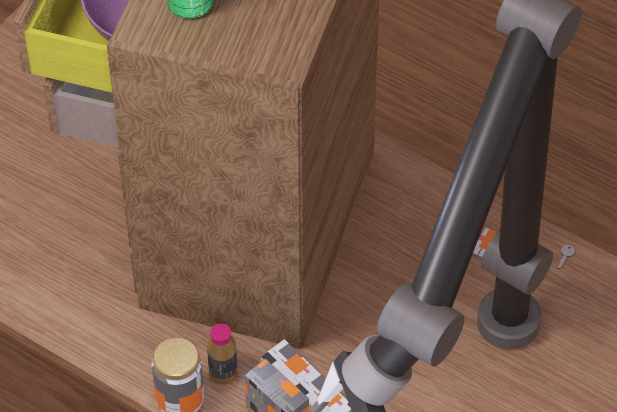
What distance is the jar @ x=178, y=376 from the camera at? Close to 2.85m.
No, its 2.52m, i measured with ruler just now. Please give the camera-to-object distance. The depth is 2.52m.
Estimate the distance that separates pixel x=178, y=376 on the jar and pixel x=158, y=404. It comes to 0.09m.
